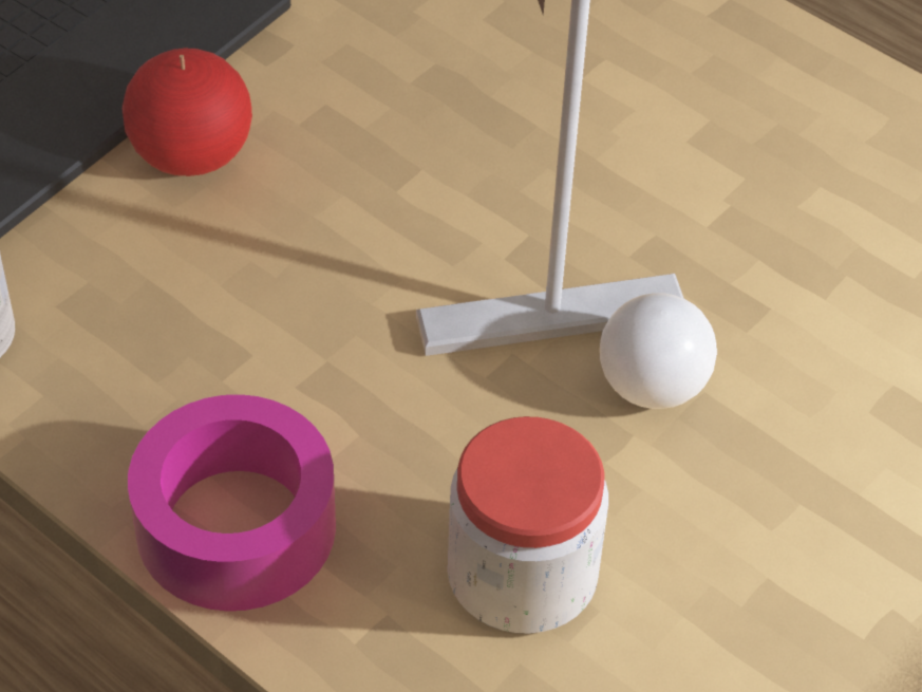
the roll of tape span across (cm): 10.8
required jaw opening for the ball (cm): 6.5
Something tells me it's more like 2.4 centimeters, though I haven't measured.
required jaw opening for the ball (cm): 6.5
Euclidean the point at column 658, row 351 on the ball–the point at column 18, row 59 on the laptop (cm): 49.4
